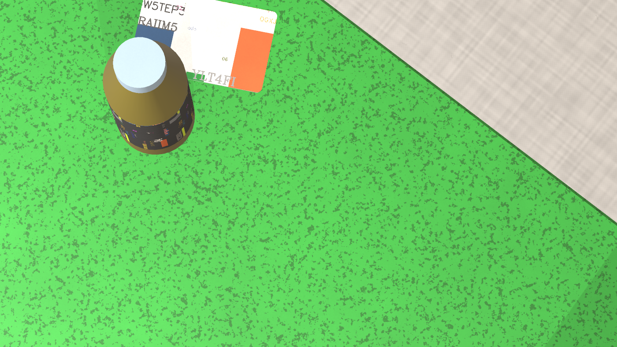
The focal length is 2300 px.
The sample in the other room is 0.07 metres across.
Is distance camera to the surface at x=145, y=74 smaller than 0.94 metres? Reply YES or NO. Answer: NO.
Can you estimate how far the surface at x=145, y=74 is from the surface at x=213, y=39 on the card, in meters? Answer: 0.15
